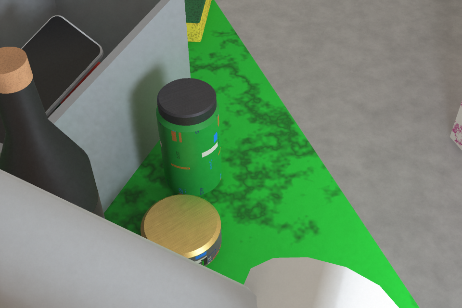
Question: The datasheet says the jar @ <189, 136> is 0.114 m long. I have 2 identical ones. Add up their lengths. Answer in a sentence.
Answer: That comes to 0.228 m.

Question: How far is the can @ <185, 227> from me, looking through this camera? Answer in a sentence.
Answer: The camera is 0.557 m from the can @ <185, 227>.

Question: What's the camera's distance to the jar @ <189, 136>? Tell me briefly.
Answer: Depth: 0.554 m.

